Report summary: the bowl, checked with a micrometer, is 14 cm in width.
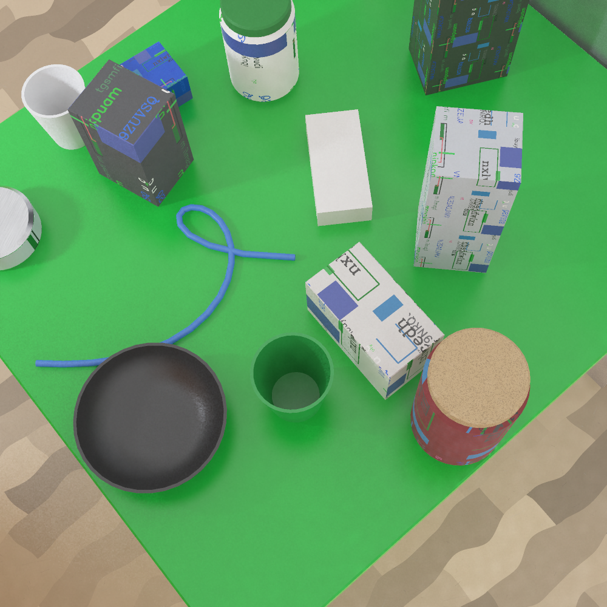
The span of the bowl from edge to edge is 14 cm.
